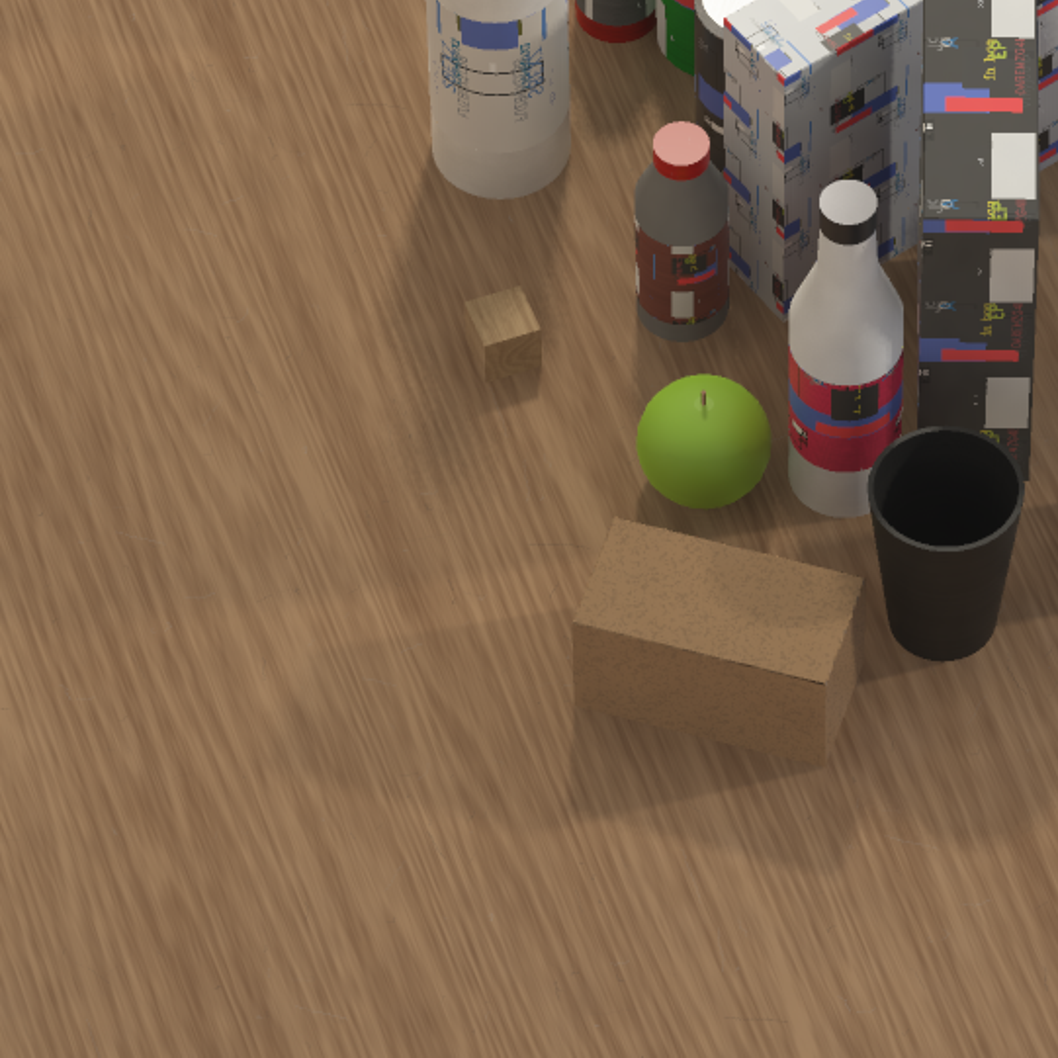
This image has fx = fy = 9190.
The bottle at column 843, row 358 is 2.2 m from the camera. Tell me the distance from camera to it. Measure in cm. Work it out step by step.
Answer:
Distance from the camera ≈ 220.0 cm (your figure)
So the depth is 220.0 cm.
